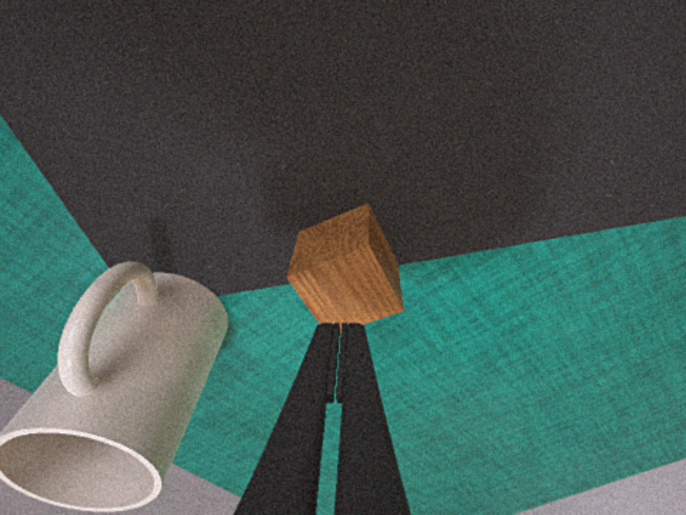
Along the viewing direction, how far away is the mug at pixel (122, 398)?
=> About 17.7 cm.
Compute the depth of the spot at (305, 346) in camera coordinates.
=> Roughly 27.7 cm from the viewpoint.
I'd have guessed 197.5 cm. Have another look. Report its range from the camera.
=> I'd estimate 27.7 cm.
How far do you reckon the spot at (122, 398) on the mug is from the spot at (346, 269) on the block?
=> Around 11.2 cm, point to point.
